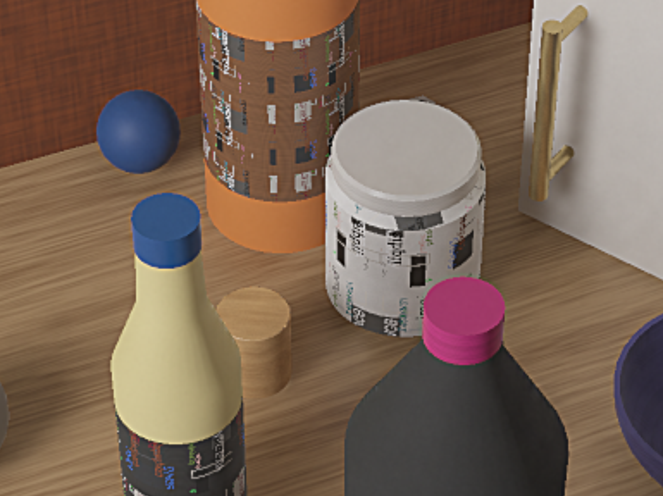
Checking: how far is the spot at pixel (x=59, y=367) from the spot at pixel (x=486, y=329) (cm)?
around 45.6 centimetres
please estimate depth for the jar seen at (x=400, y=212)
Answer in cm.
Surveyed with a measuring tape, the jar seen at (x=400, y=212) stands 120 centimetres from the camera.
120 centimetres
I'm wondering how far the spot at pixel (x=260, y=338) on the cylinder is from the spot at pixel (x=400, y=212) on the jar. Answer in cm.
around 9.8 centimetres
